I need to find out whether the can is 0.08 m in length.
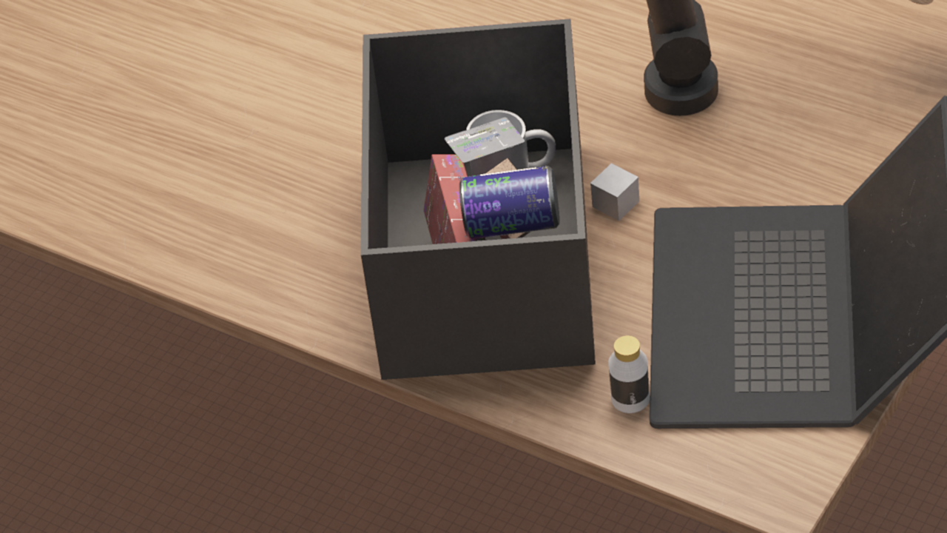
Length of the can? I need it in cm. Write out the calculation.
Depth: about 329.5 cm
Edge pixels: (461, 209), (557, 196)
Apparent size = sqrt((557 - 461)^2 + (209 - 196)^2) = 97 px
Focal length: about 2820 px
Actual size = depth * apparent size / focal length = 329.5 * 97 / 2820 = 11.3 cm
